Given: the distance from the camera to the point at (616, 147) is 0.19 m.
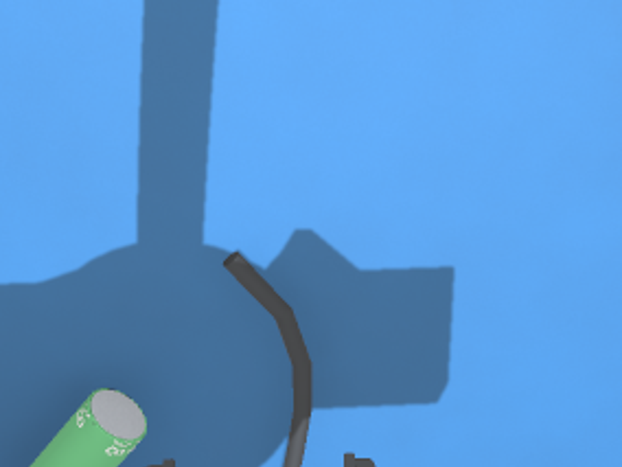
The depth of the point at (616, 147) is 0.19 m.
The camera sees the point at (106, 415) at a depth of 0.21 m.
